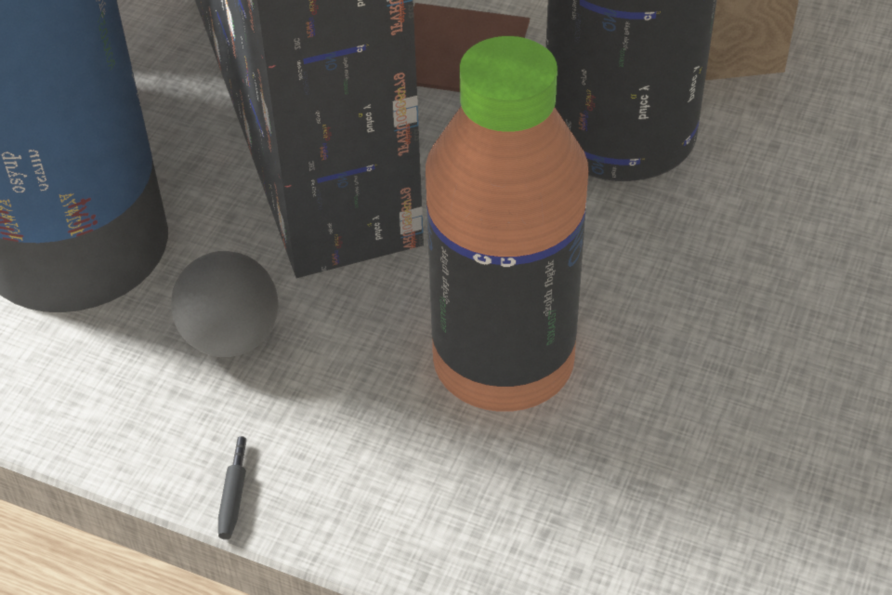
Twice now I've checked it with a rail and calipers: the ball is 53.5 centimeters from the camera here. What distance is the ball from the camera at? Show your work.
Depth = 53.5 cm, as given
Answer: 53.5 cm
